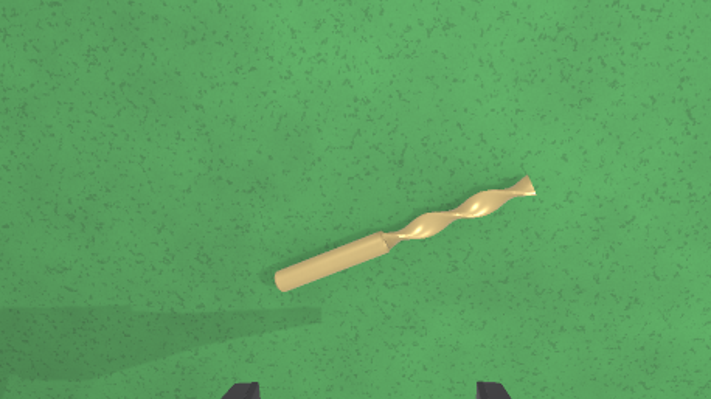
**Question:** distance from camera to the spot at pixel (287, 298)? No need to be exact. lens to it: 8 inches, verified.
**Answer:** 8 inches.

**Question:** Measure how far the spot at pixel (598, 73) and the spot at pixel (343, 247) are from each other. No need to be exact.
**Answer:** 4 inches.

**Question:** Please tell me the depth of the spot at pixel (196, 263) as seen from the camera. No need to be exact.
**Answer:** 8 inches.

